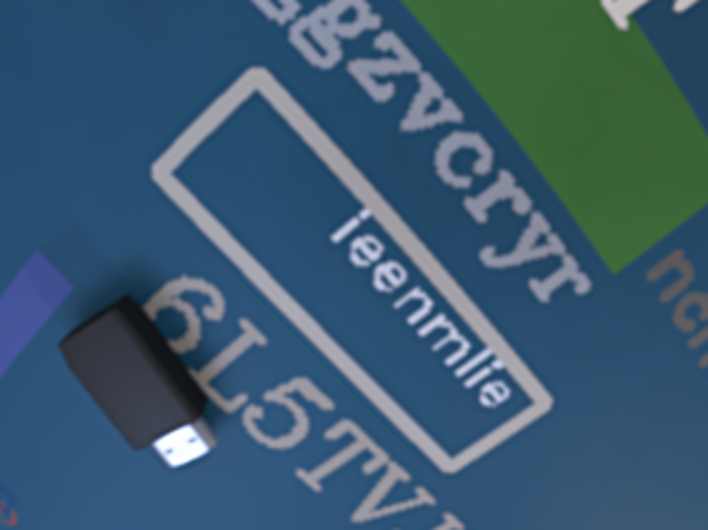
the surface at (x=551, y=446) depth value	15.3 cm
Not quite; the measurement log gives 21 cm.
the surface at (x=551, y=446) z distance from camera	21 cm
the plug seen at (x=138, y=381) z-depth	19 cm
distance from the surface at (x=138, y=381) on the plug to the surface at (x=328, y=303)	6.6 cm
